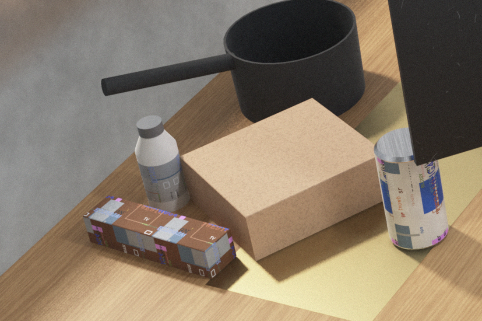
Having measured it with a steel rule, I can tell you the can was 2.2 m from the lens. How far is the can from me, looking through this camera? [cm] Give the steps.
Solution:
Depth ≈ 220.0 cm (as stated)
So the depth is 220.0 cm.
